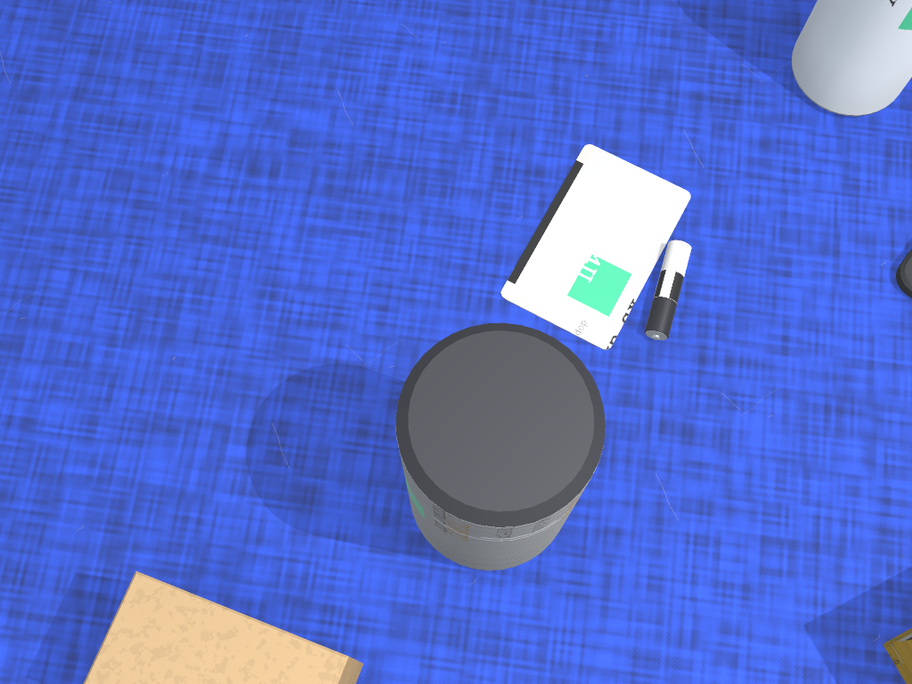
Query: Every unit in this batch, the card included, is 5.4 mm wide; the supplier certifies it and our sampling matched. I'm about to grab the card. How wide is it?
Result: That 5.4 mm doesn't fit this picture. I'd estimate 5.4 centimeters.
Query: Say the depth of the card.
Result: 49.6 centimeters
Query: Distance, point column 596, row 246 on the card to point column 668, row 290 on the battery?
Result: 3.9 centimeters
